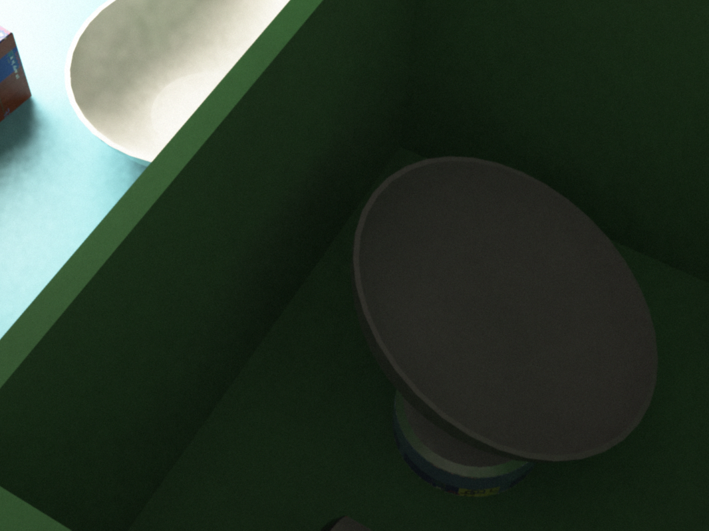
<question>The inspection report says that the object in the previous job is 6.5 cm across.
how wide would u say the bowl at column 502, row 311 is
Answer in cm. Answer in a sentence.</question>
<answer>The width across the bowl at column 502, row 311 works out to 17.6 cm.</answer>
